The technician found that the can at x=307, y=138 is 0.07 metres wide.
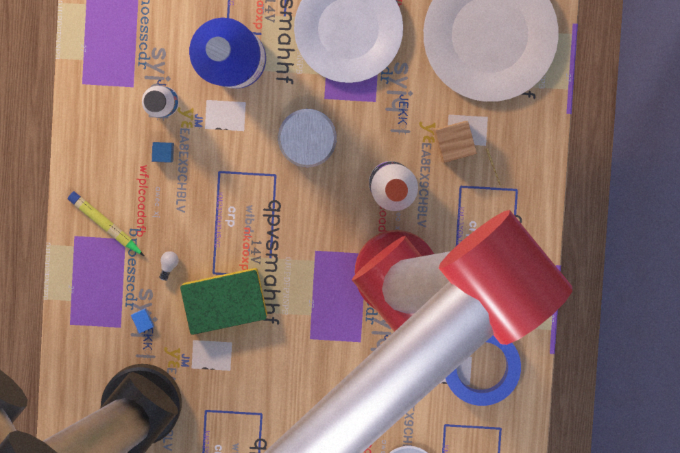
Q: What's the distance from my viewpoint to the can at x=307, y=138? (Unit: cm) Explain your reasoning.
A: Physical size = 7.0 cm (from the question)
Edges: (278, 138), (336, 138)
Size in the image = 336 − 278 = 58 px
Focal length ≈ 1320 px
Distance = focal length × physical size ÷ size in the image = 1320 × 7.0 ÷ 58 = 159.3 cm
